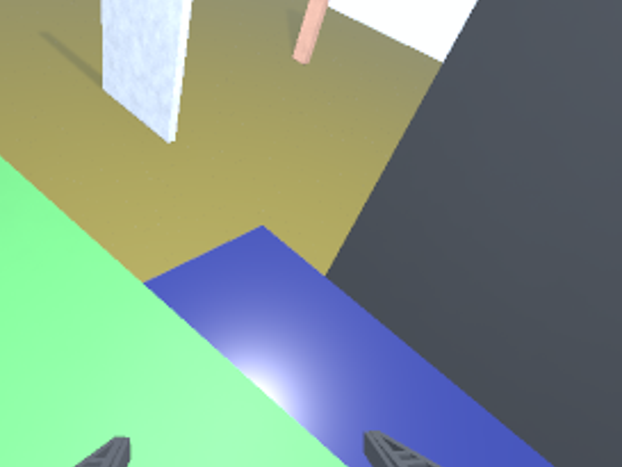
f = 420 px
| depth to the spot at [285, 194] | 198.7 cm. |
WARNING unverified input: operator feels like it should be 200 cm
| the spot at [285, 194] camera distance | 198.7 cm. |
